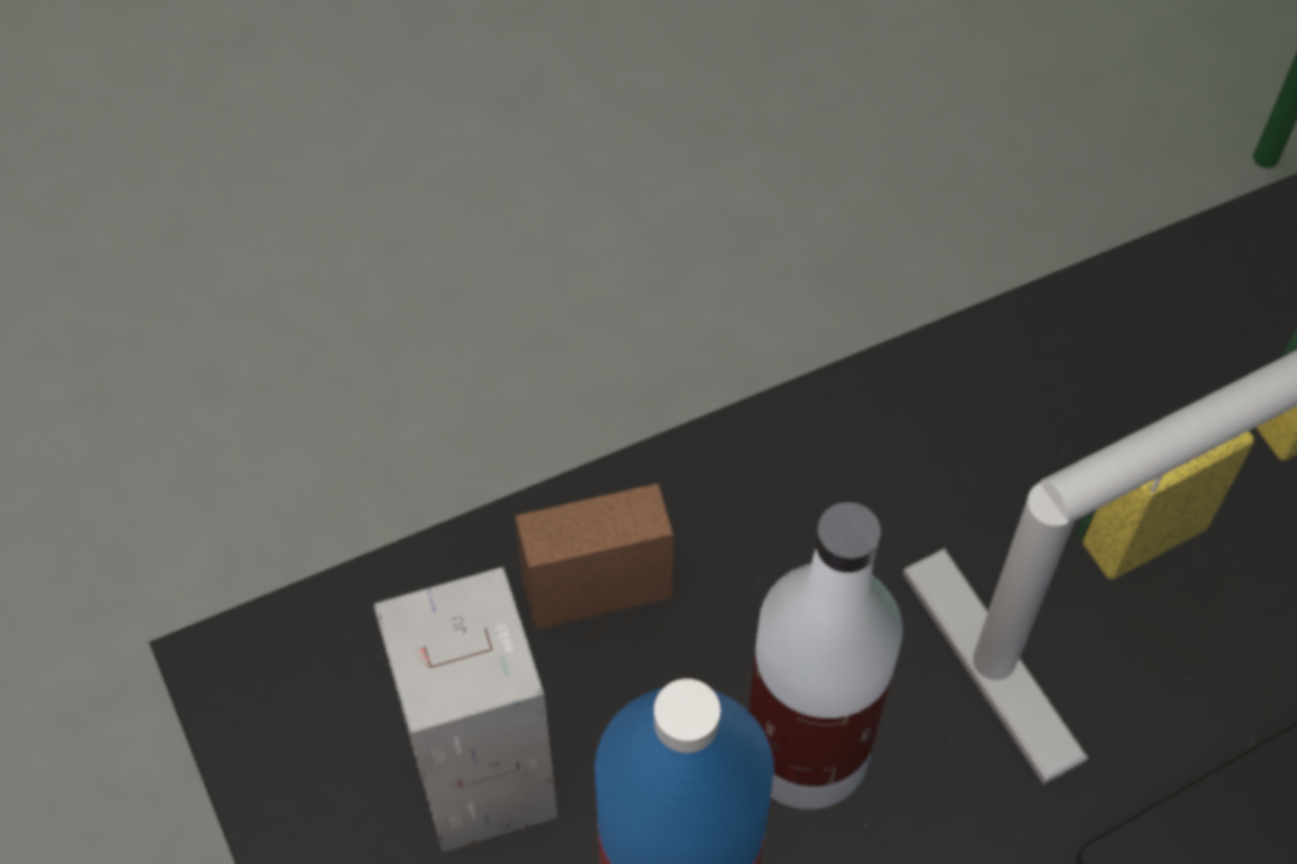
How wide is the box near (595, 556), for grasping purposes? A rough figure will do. ~9 cm.
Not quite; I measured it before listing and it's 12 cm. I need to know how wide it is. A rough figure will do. 12 cm.
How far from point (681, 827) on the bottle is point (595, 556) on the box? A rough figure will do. ~37 cm.
